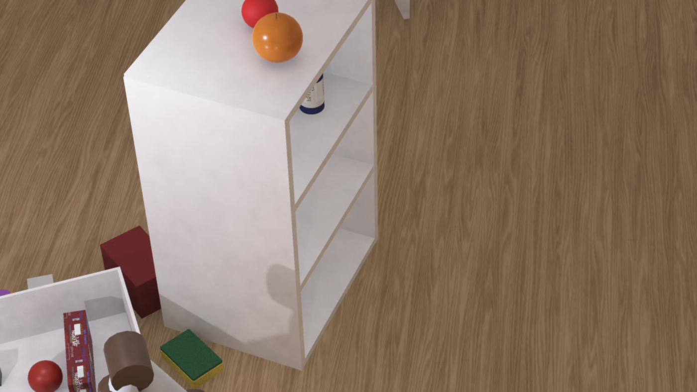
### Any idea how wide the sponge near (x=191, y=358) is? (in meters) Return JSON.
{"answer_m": 0.07}

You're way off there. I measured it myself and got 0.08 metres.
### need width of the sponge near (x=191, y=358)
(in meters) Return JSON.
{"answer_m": 0.08}

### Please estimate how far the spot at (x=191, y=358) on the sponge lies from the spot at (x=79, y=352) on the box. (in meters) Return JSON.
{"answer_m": 0.22}

